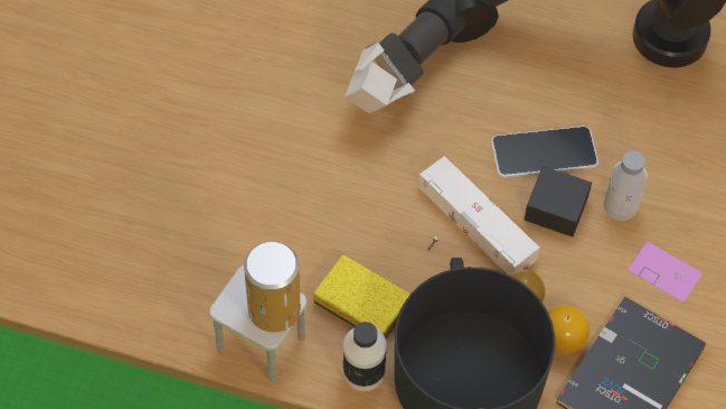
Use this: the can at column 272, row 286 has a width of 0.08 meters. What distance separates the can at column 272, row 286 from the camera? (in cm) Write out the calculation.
Physical size = 8.0 cm, as given
Edge pixels: (246, 287), (299, 285)
Size in pixels = sqrt((299 - 246)**2 + (287 - 285)**2) = 53 px
Focal length ~ 1650 px
Distance = focal length * physical size / size in pixels = 1650 * 8.0 / 53 = 249.1 cm
